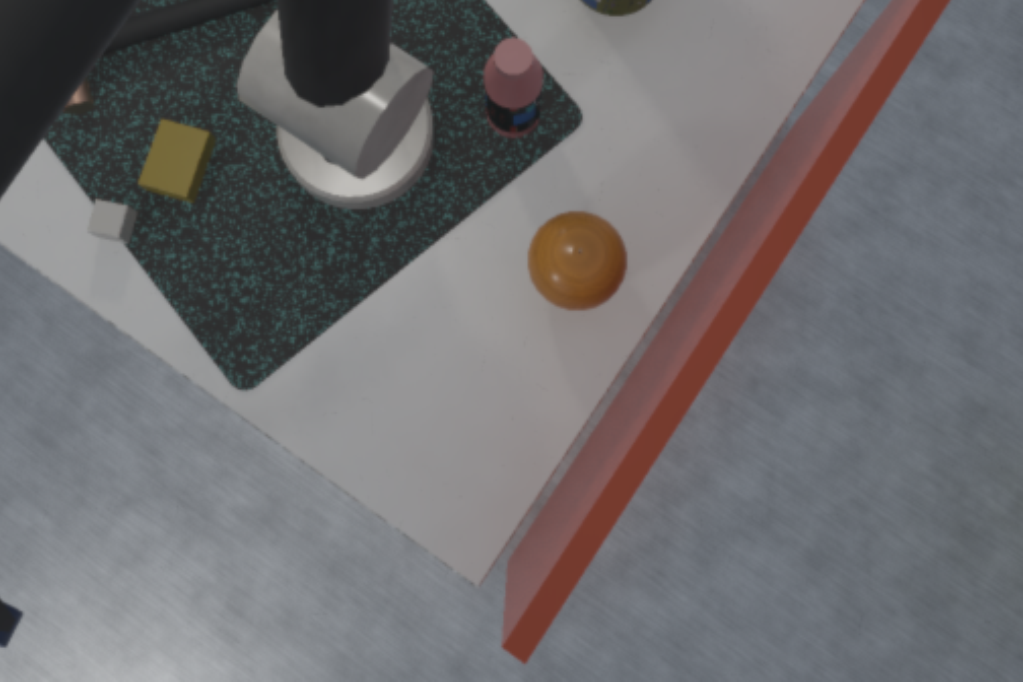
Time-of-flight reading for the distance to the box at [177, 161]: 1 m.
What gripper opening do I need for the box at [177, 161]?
0.049 m

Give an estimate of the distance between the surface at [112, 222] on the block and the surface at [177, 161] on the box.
0.073 m

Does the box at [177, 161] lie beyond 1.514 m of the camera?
no

